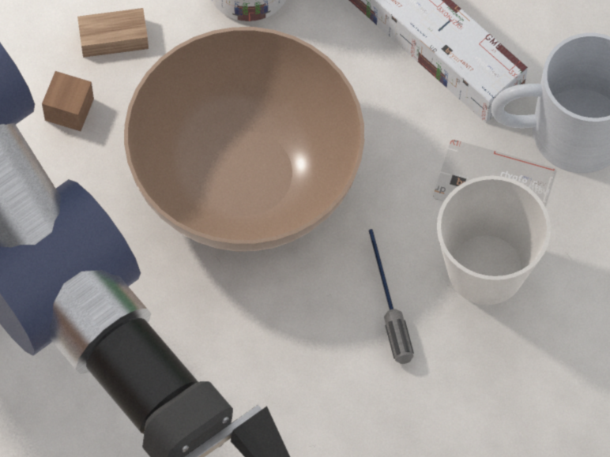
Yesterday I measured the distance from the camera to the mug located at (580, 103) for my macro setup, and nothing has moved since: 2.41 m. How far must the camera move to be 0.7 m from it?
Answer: 1.71 m.
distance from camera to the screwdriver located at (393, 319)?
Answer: About 2.31 m.
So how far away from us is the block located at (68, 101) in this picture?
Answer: About 2.37 m.
